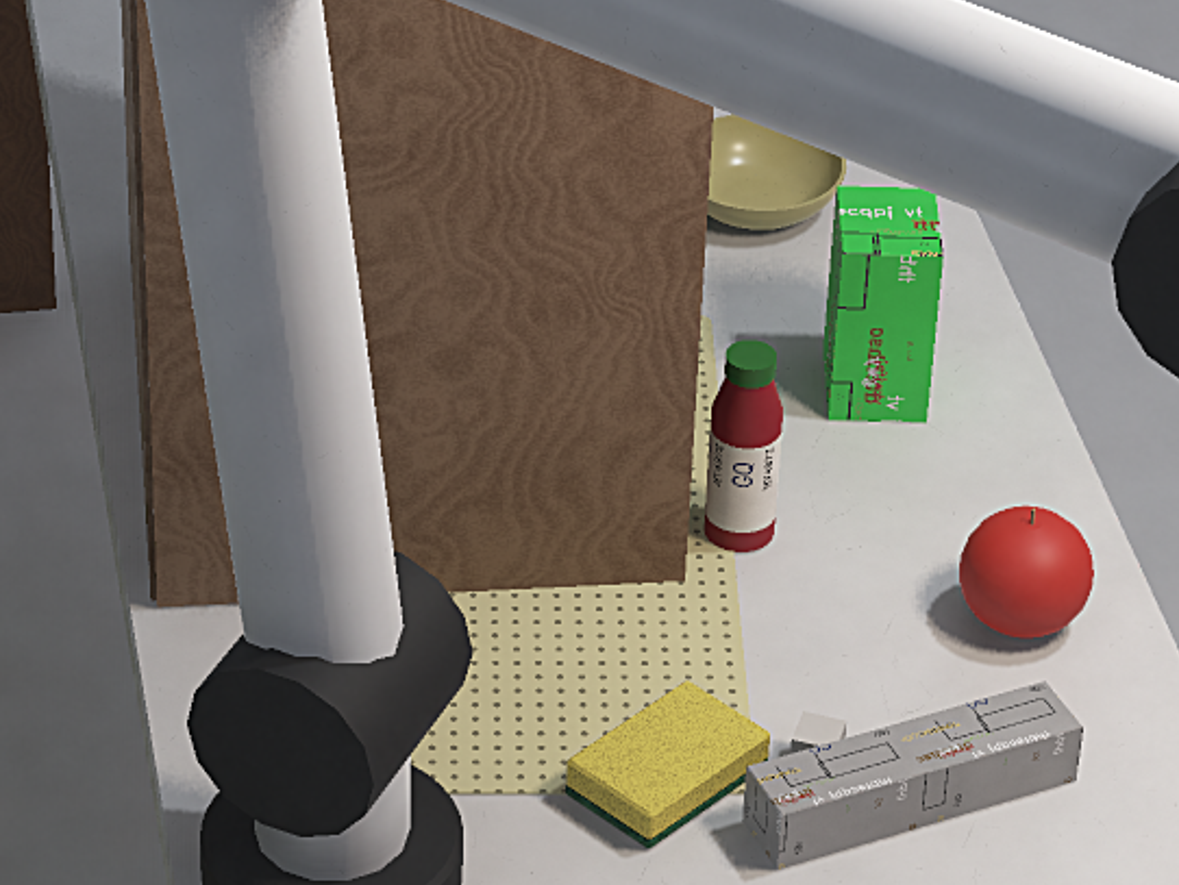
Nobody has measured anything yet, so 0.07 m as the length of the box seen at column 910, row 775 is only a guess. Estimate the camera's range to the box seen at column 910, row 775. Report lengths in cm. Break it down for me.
Actual size ~ 19.5 cm
Edges: (745, 823), (1077, 724)
Size in the image = sqrt((1077 - 745)**2 + (823 - 724)**2) = 346 px
Focal length ~ 4290 px
Depth = focal length * actual size / size in the image = 4290 * 19.5 / 346 = 241.8 cm
